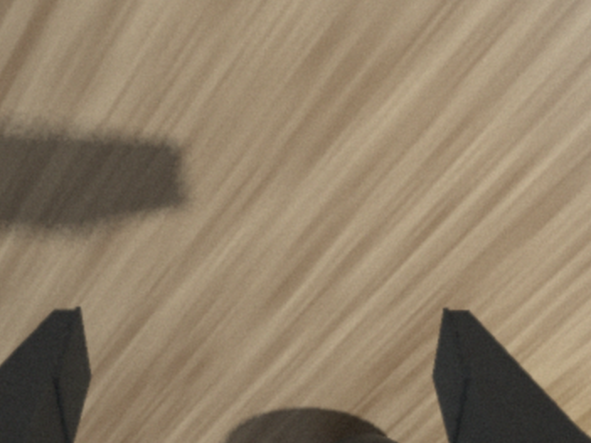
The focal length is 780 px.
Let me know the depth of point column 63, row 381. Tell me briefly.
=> 130 mm.
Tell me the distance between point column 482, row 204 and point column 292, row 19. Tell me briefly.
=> Approximately 70 mm.
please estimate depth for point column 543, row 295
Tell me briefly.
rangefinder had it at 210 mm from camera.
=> 210 mm from the camera.
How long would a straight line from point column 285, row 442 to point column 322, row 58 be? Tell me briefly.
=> 124 mm
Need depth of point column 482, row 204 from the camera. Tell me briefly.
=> 199 mm.
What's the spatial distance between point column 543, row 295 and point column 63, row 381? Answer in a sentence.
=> It comes to 135 mm.
